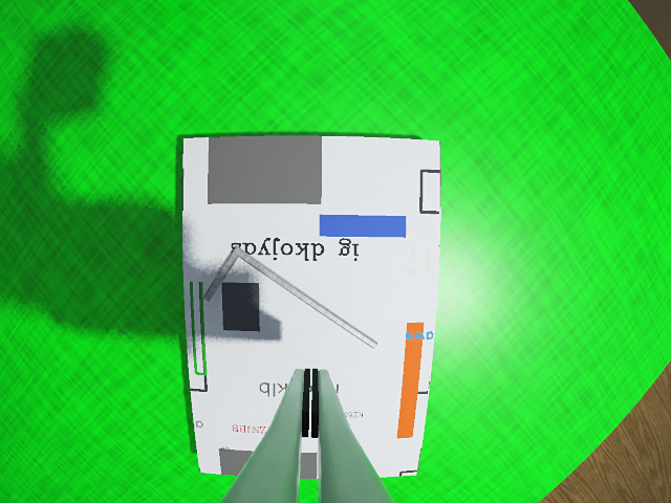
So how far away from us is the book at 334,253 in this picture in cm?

18.5

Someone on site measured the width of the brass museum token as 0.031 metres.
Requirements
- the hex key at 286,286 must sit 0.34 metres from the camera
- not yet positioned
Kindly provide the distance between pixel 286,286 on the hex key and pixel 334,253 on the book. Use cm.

2.7

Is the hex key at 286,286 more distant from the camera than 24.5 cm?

Nope.

